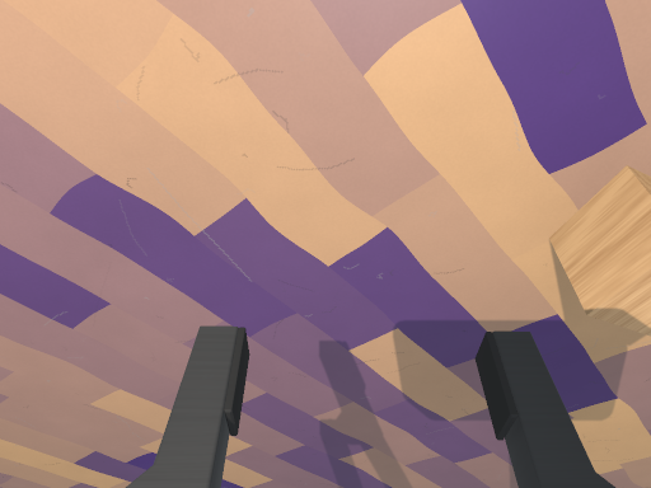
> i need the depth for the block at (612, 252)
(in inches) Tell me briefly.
It's about 5.6 in away.
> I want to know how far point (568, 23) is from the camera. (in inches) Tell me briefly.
Point (568, 23) sits about 4.6 in away.
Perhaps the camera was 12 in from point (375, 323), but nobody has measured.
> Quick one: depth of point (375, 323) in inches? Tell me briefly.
About 8 in.
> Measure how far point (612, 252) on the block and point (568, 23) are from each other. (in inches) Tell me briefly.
Somewhere around 2.6 in.
